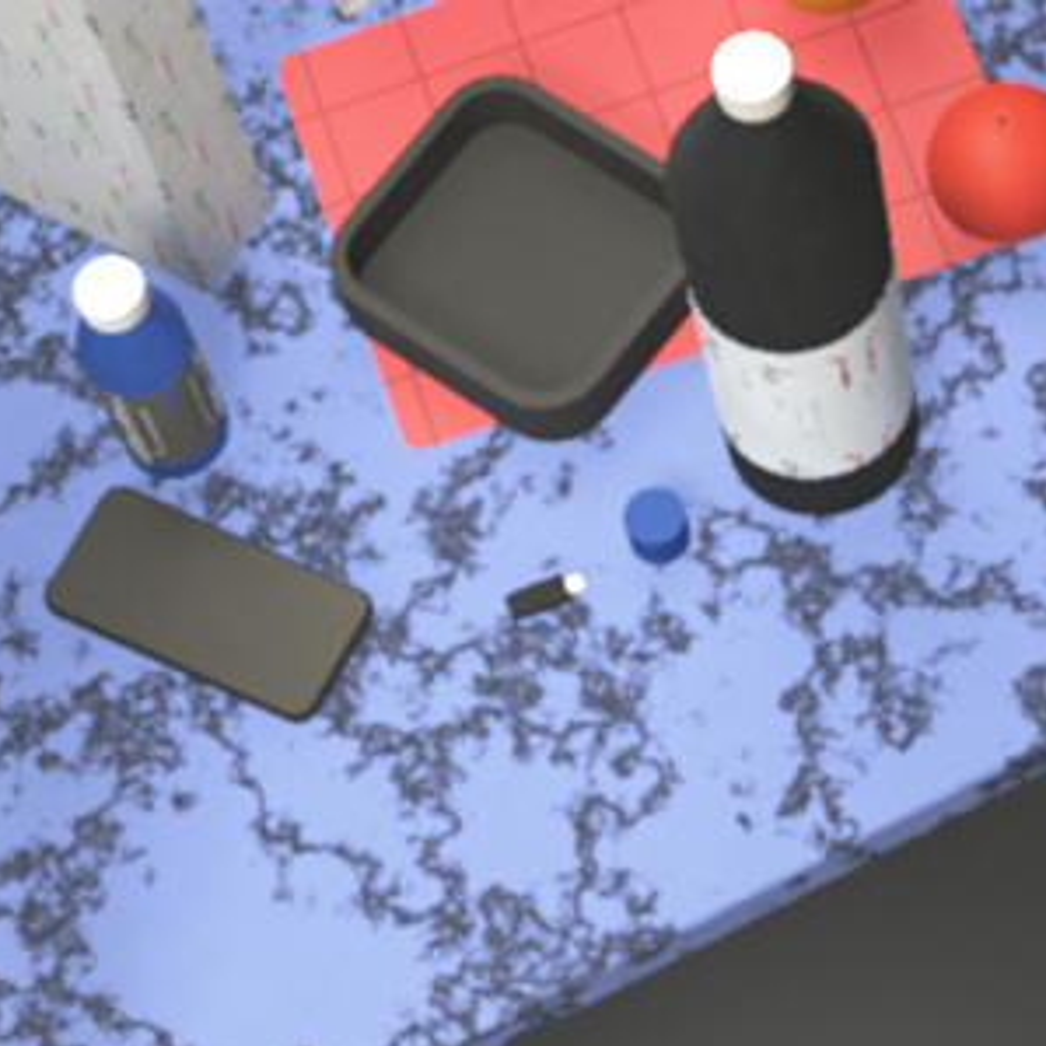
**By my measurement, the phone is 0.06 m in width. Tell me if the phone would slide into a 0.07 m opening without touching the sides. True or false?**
True

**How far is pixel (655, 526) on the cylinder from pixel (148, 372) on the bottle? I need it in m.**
0.21 m

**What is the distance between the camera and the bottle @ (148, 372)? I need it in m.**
1.85 m

